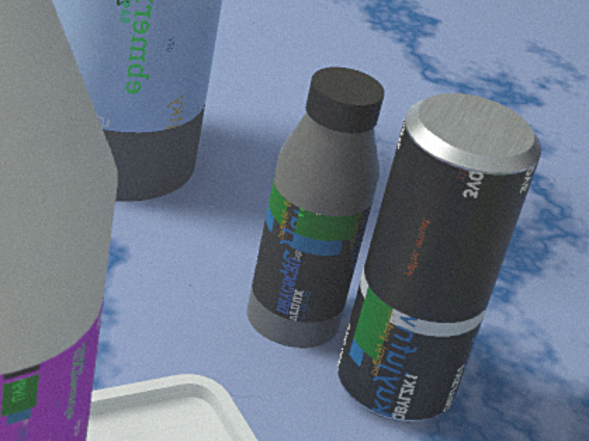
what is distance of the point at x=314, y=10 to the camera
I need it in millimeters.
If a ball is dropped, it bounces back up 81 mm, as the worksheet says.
861 mm
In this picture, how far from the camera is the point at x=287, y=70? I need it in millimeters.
786 mm
